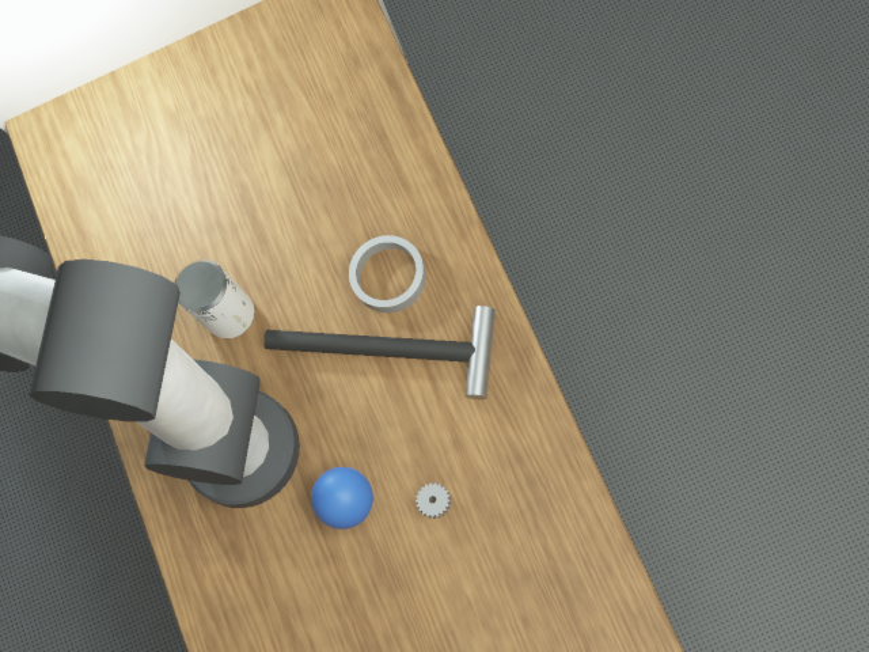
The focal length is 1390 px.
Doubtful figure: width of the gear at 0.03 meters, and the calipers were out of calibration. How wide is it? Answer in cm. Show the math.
Depth ≈ 164.2 cm
Endpoints: (421, 513), (445, 489)
Span in the image = √((445 − 421)² + (513 − 489)²) = 34 px
Actual span = depth × span in the image ÷ focal length = 164.2 × 34 ÷ 1390 = 4.0 cm
